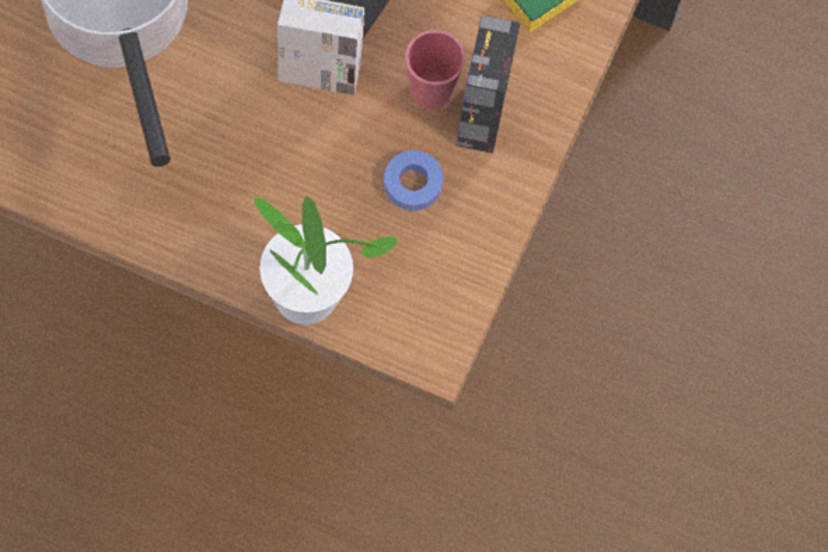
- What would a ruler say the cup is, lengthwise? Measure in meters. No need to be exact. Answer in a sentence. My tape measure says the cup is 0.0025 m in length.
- I think there's been a mix-up: it looks like 0.1 m, not 0.0025 m.
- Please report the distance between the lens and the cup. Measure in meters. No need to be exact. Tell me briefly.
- 2.9 m, roughly.
